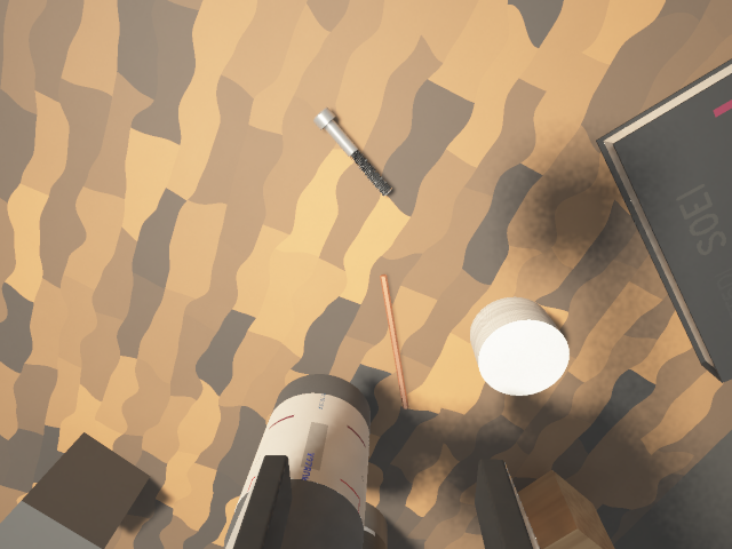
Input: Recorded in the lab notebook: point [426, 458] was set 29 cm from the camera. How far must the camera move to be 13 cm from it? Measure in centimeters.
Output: It works out to 16 cm.
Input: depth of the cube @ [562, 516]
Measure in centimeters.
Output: Measured from the camera, the cube @ [562, 516] is 26.1 cm away.
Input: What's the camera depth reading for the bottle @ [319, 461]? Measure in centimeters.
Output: The bottle @ [319, 461] has a depth from the camera of 20.6 cm.
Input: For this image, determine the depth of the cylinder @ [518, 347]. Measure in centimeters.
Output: The scene depth at the cylinder @ [518, 347] is 22.4 cm.
